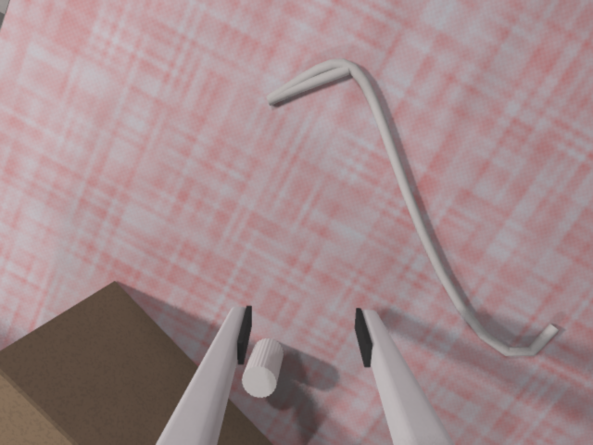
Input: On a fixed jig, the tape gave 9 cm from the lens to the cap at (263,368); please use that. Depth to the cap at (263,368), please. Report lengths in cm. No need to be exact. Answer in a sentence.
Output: That's 9 cm.
